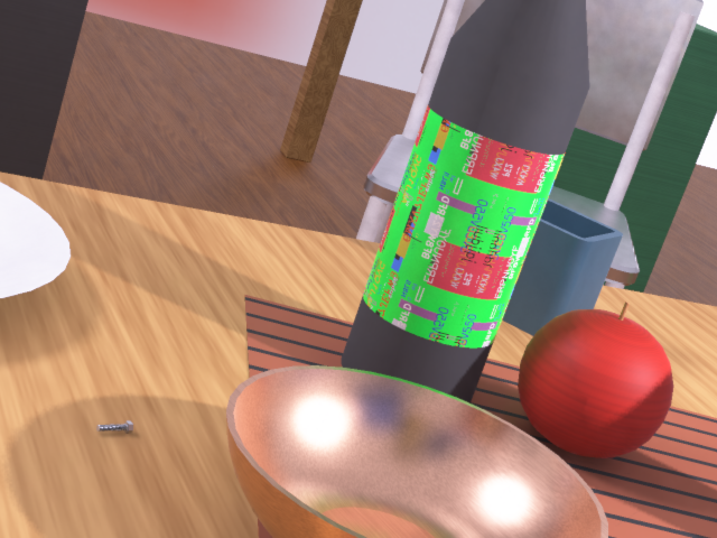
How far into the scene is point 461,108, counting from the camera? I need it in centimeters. Around 66.4 centimetres.
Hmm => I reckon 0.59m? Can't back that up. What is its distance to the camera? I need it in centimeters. Close to 66.4 centimetres.
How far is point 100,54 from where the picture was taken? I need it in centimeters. 438.6 centimetres, roughly.
